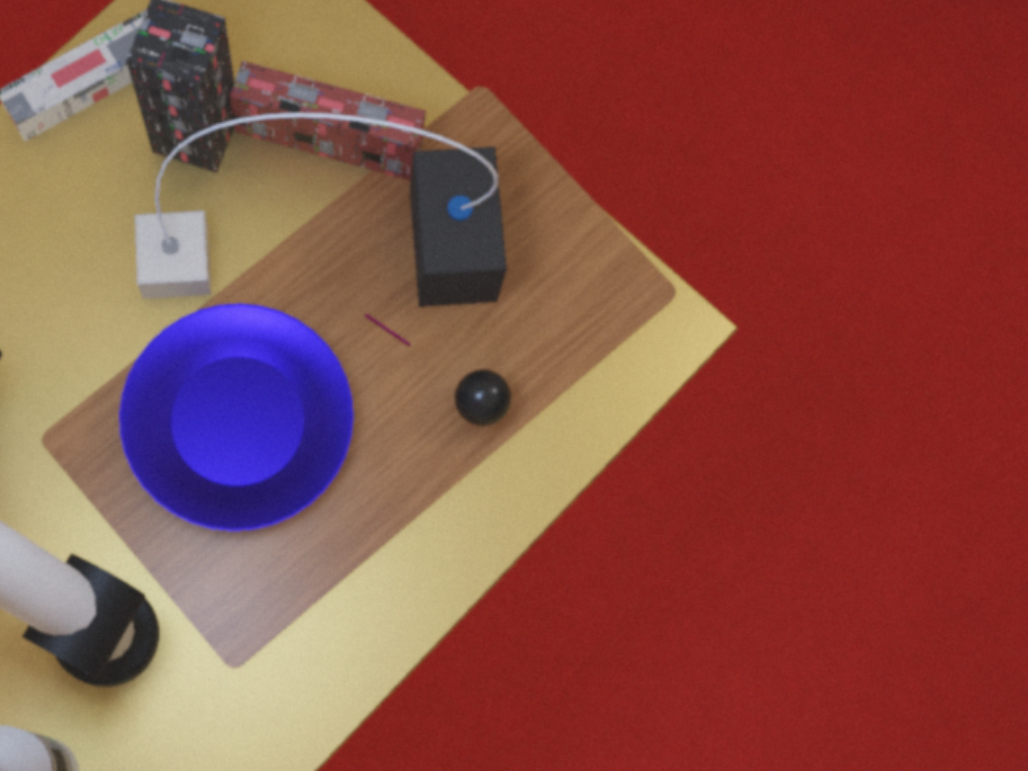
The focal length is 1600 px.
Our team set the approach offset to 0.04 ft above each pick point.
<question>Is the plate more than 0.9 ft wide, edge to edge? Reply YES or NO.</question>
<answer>NO</answer>
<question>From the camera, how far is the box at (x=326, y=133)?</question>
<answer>5.3 ft</answer>
